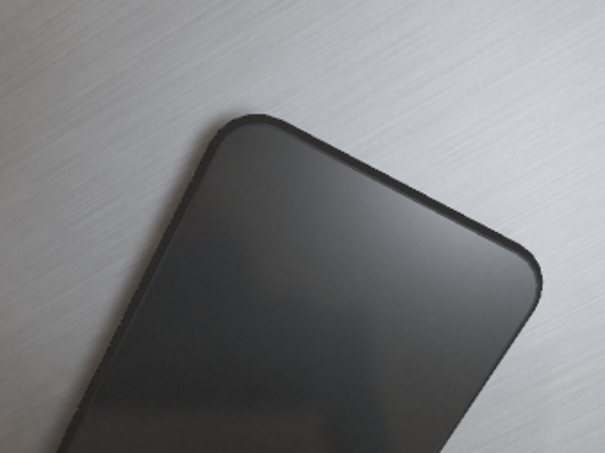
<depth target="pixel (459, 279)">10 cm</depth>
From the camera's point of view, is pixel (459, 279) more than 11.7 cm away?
nope
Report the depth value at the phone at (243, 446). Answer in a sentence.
The distance from the camera to the phone at (243, 446) is 10 cm.
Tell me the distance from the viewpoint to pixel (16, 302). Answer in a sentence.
Measured from the camera, pixel (16, 302) is 9.8 cm away.
